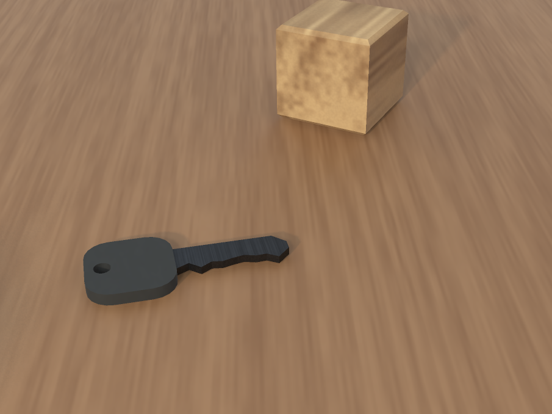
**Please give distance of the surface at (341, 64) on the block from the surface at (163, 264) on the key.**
about 8.5 centimetres

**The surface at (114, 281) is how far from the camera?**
about 18.5 centimetres

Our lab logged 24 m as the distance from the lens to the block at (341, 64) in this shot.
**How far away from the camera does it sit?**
About 24 centimetres, going by the photo. Is 24 m a typo?

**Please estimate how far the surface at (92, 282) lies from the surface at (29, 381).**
about 2.9 centimetres

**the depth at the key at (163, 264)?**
about 19 centimetres

